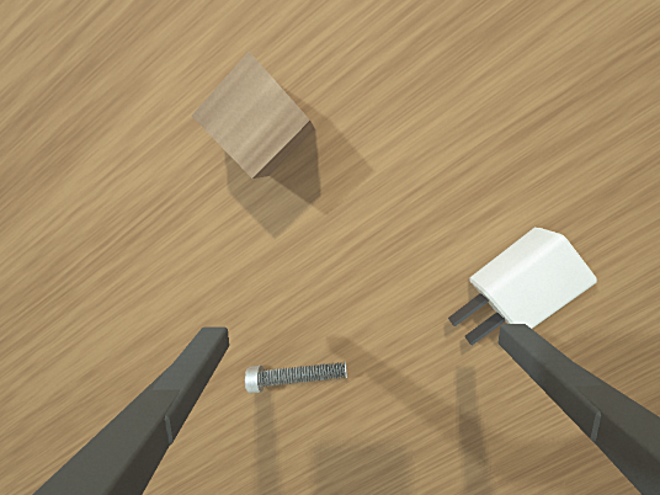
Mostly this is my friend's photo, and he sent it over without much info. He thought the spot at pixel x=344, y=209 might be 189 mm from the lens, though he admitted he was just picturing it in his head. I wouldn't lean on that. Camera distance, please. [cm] 13.7 cm
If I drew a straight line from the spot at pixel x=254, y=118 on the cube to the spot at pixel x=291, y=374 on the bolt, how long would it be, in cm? 11.6 cm
